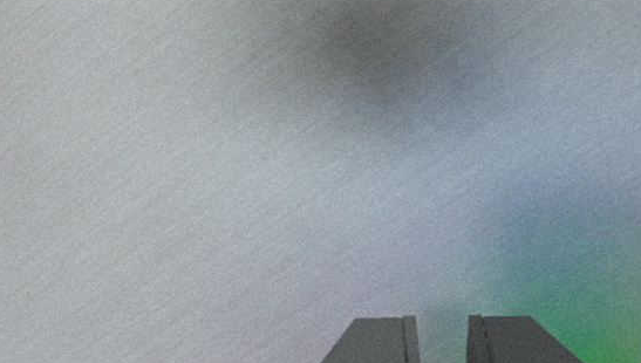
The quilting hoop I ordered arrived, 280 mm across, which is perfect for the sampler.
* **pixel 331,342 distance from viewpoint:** 169 mm.
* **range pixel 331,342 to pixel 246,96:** 59 mm.
